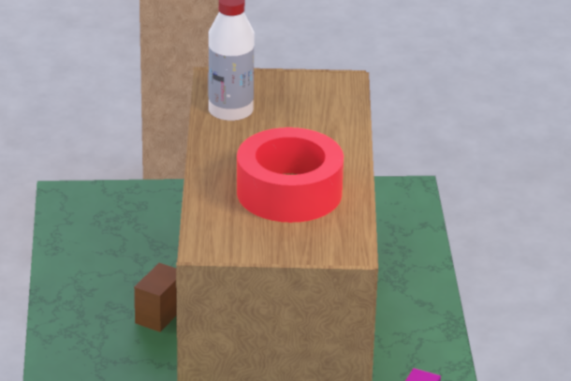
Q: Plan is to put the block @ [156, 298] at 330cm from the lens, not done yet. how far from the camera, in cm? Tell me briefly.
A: Somewhere near 250cm.
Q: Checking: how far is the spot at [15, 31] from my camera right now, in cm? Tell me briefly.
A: Maybe 487cm.
